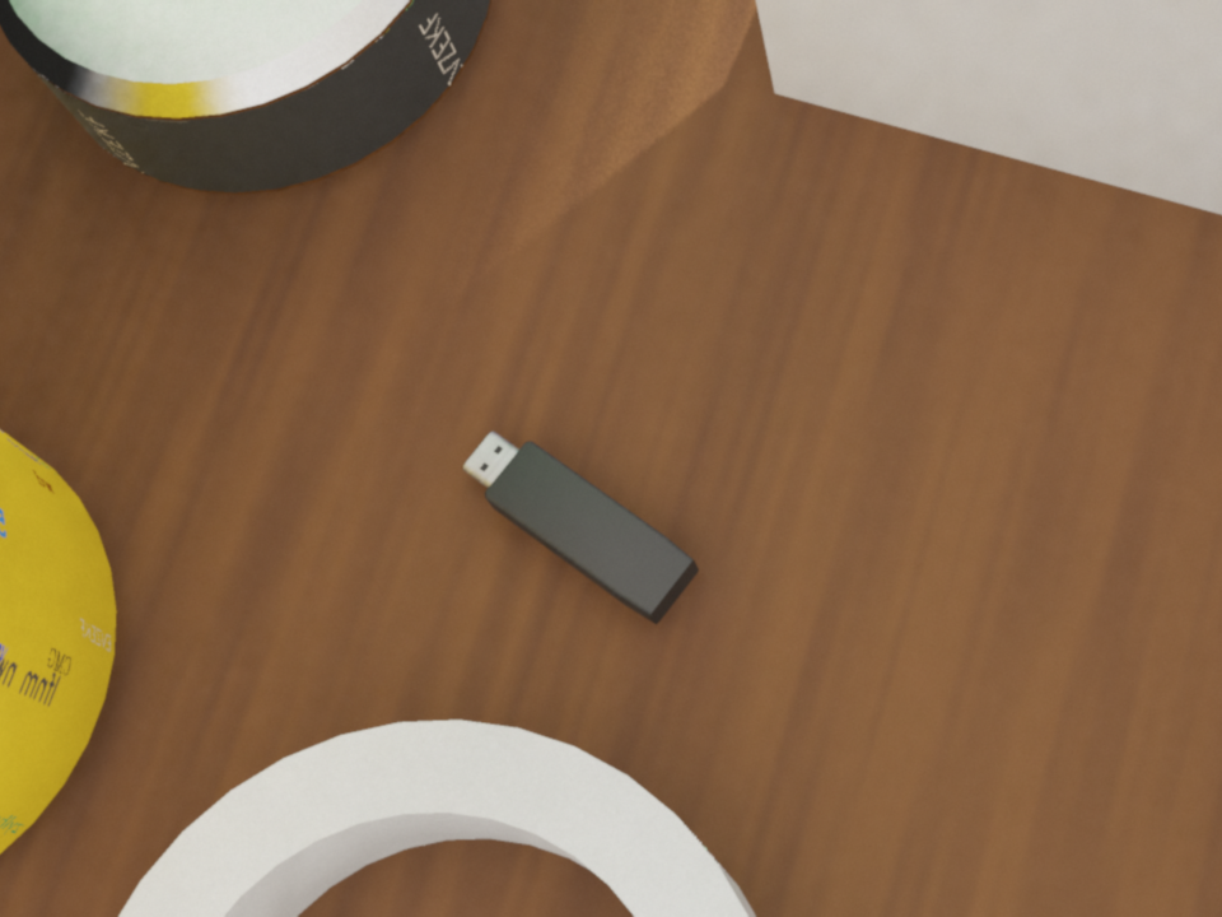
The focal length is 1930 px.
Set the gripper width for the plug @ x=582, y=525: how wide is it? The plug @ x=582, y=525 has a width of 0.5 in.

0.5 in

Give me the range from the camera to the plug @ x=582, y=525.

roughly 12.4 in

